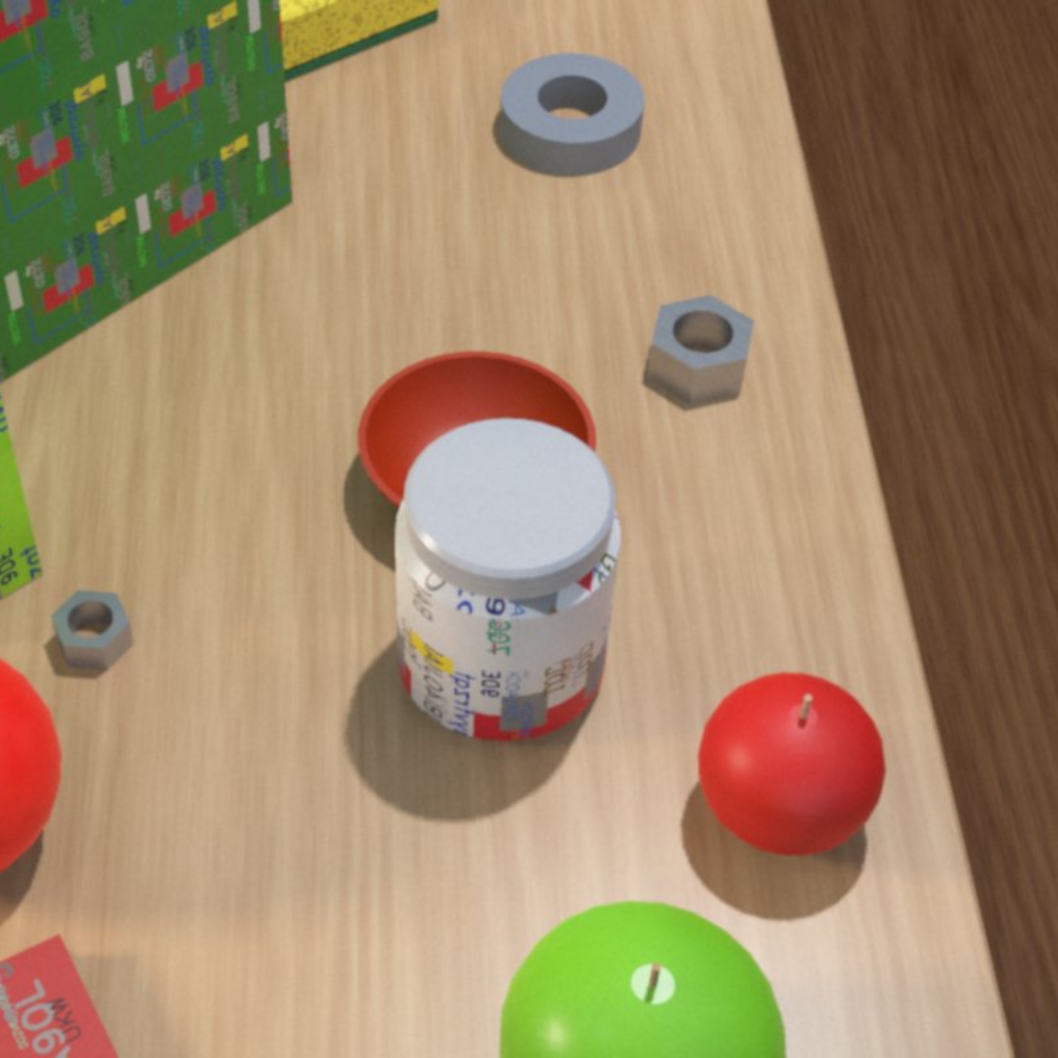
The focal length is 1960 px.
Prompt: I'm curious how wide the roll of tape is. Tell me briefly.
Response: About 0.064 meters.

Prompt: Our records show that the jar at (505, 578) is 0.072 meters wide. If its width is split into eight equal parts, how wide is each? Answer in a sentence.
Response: That would be 0.009 meters.

